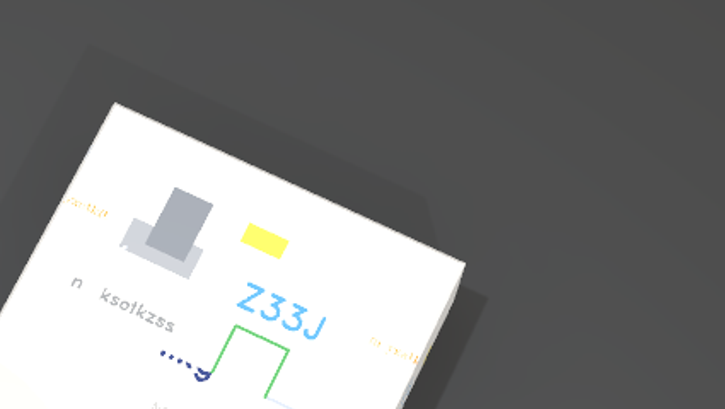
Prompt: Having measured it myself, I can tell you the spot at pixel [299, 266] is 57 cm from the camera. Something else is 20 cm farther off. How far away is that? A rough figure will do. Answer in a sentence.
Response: It works out to 77 cm.

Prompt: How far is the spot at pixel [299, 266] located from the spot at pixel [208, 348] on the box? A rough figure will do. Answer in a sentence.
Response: The vector from the spot at pixel [208, 348] on the box to the spot at pixel [299, 266] has a length of 3 cm.

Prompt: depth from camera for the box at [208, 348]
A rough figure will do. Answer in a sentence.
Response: The box at [208, 348] has a depth from the camera of 56 cm.

